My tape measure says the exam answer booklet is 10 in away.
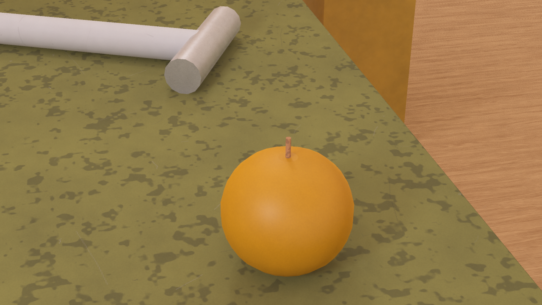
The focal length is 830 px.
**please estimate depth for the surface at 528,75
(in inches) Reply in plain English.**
Looks like 94.3 in.

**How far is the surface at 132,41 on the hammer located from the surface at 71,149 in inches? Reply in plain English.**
Roughly 5.4 in.

